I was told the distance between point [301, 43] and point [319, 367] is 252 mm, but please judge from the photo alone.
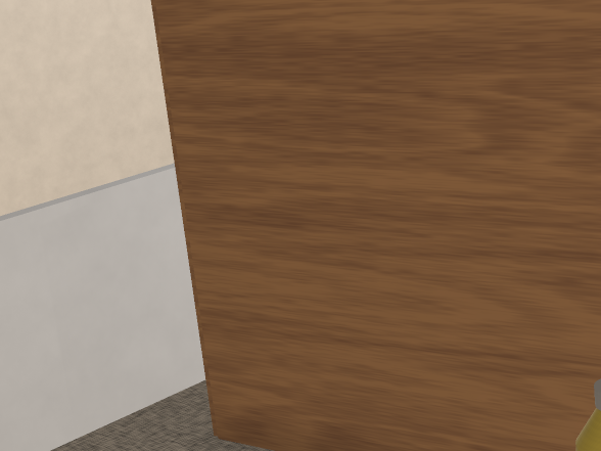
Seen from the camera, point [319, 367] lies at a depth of 1043 mm.
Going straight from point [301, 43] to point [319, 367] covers 255 mm.
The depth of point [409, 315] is 975 mm.
